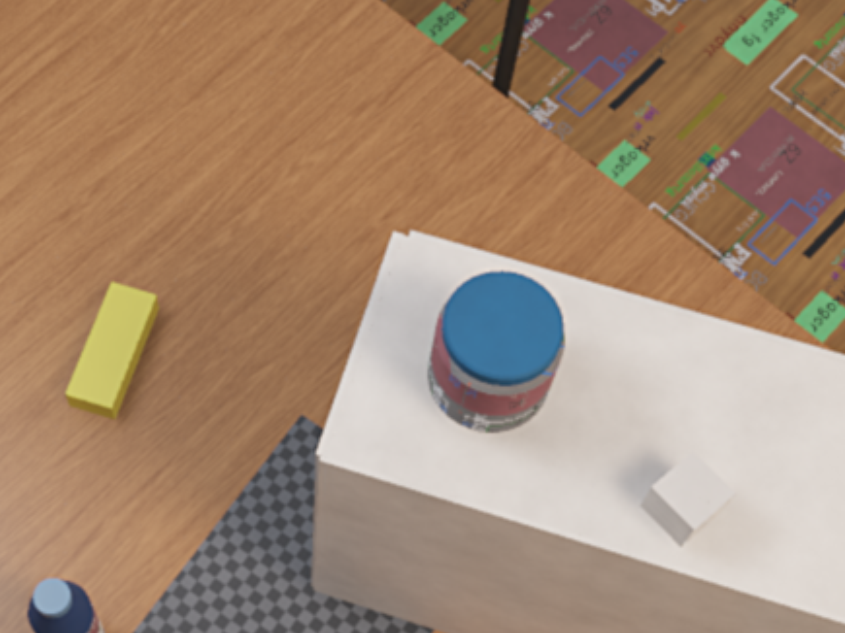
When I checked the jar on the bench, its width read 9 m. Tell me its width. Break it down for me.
9 m can't be right, so I'll go by the picture.
Depth ≈ 106.1 cm
Edges: (433, 339), (559, 364)
Size in the image = √((559 - 433)² + (364 - 339)²) = 128 px
Focal length ≈ 1560 px
Physical size = depth × size in the image / focal length = 106.1 × 128 / 1560 = 8.7 cm
